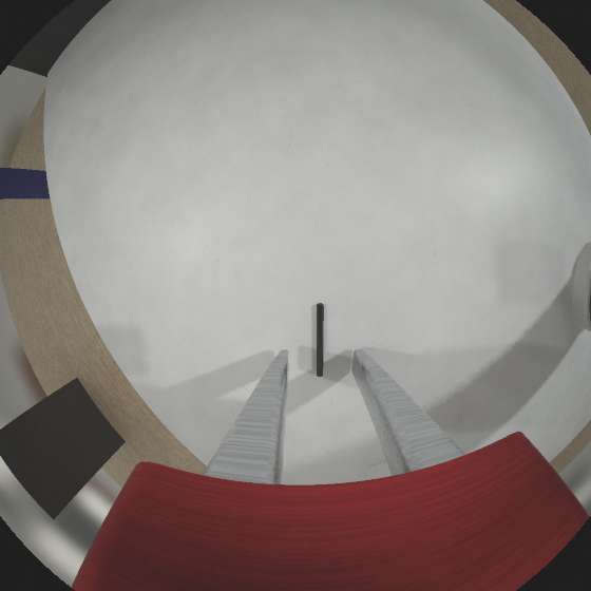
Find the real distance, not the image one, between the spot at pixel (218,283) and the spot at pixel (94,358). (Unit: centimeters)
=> 186.9 centimetres.
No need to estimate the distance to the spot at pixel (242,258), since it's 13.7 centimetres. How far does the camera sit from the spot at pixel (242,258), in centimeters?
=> 13.7 centimetres.
